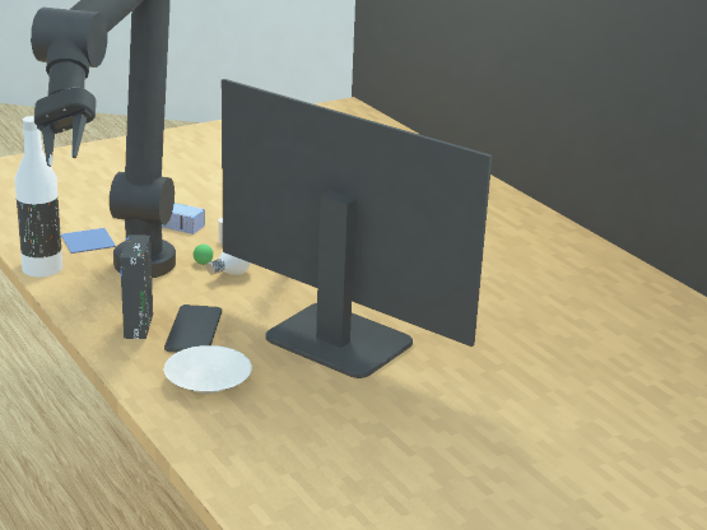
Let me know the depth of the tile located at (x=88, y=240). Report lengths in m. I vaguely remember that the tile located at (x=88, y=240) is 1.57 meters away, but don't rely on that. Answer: 2.55
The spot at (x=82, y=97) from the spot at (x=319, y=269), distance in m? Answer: 0.48
